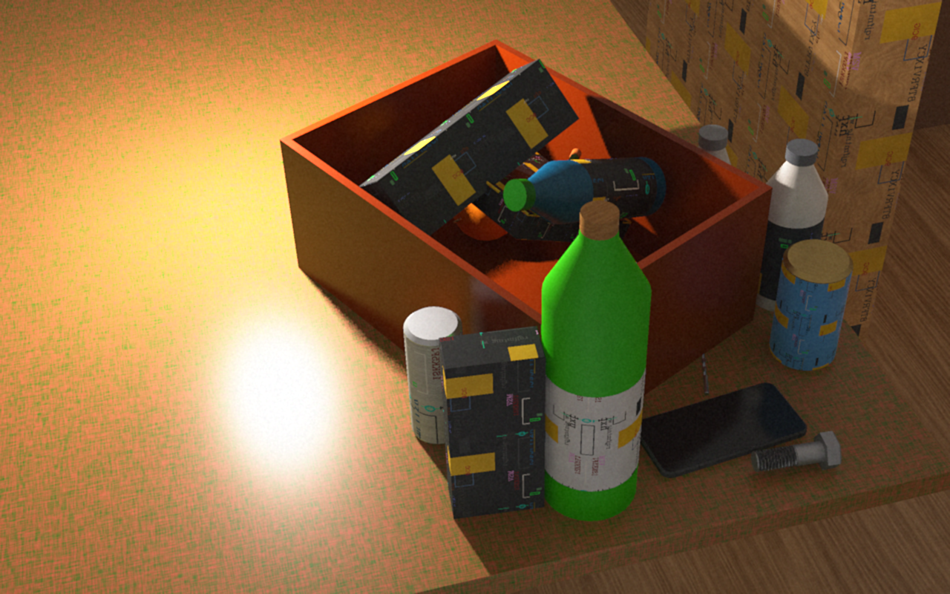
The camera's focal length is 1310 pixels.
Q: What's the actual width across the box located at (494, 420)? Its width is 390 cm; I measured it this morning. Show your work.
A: 390 cm can't be right, so I'll go by the picture.
Distance from the camera ~ 110.5 cm
Opposite edges: (444, 425), (544, 419)
Span in pixels = sqrt((544 - 444)**2 + (425 - 419)**2) = 100 px
Actual span = distance from the camera * span in pixels / focal length = 110.5 * 100 / 1310 = 8.4 cm
